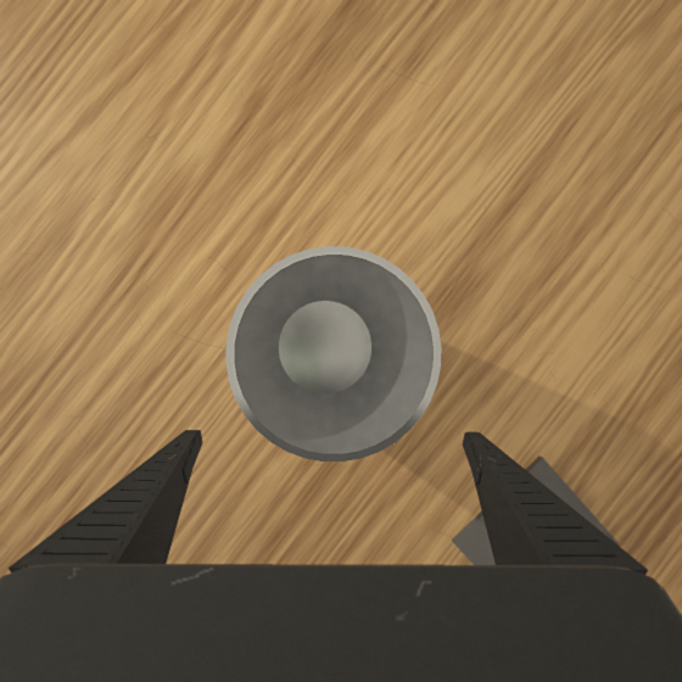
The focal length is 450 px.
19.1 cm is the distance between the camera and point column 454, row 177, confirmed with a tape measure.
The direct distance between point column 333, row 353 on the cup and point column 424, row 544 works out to 9.3 cm.
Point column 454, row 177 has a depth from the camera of 19.1 cm.
